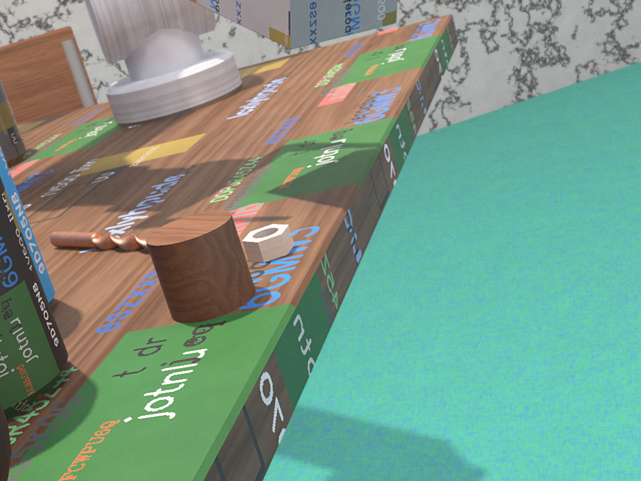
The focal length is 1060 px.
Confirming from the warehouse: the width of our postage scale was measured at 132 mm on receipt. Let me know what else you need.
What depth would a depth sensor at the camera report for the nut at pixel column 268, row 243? 469 mm.
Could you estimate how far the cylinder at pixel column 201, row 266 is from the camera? 416 mm.
